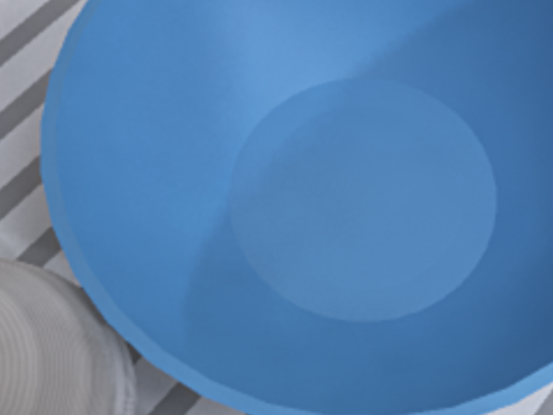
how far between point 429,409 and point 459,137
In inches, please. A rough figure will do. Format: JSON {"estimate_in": 3}
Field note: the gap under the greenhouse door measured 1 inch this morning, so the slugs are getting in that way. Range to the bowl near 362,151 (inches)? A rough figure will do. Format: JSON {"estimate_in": 7}
